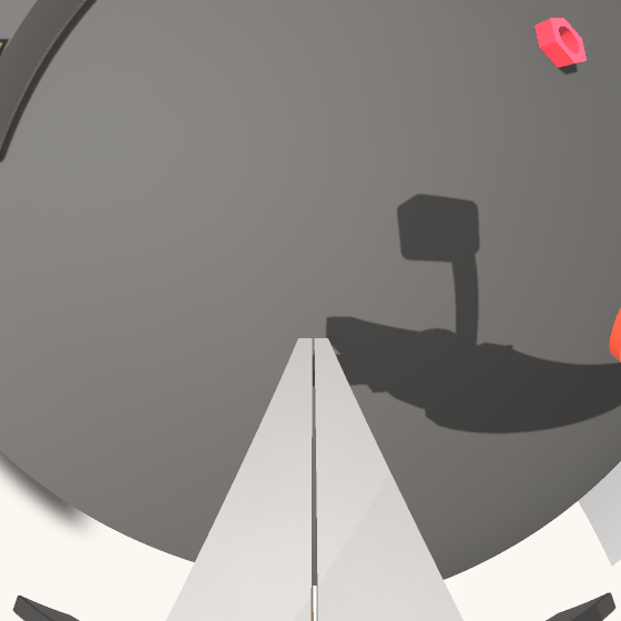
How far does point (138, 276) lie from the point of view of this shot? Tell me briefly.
Looks like 0.145 m.
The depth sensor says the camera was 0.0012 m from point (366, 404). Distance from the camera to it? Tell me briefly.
It looks closer to 0.185 m, so I'd double-check that 0.0012 m.
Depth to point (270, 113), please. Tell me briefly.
Around 0.112 m.
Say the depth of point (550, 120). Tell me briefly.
Approximately 0.103 m.
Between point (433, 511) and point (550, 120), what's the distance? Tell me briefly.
Roughly 0.411 m in a straight line.
